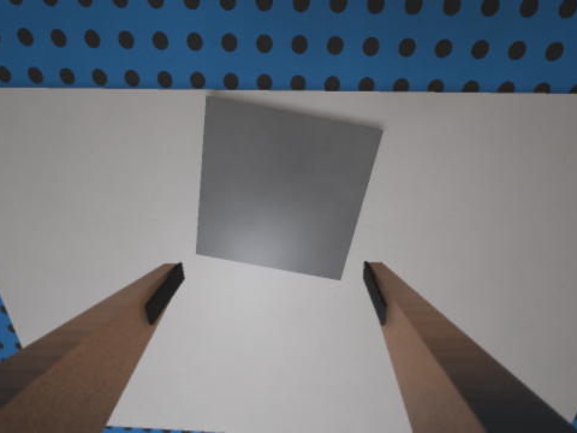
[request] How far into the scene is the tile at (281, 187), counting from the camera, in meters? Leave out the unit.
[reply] 0.185
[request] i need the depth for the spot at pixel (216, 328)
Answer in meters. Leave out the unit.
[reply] 0.235
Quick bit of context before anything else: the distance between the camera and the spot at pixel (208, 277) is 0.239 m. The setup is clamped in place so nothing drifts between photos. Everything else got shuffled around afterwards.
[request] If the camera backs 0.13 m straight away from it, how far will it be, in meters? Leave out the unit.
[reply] 0.369
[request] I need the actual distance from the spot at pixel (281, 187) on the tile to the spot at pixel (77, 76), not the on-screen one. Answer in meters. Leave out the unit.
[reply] 0.157
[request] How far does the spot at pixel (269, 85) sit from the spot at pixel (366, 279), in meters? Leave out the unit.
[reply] 0.143
